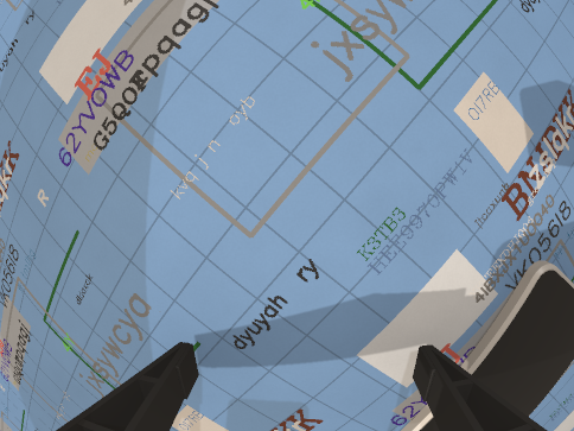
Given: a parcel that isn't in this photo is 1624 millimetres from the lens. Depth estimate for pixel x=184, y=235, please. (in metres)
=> 0.095 m
